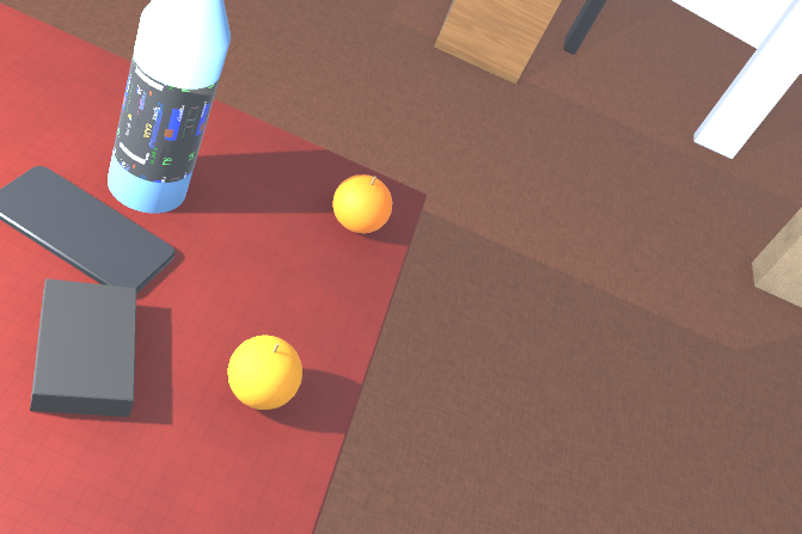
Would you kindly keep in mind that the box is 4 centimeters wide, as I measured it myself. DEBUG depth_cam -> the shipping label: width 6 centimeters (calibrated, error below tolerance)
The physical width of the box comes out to 4 centimeters.
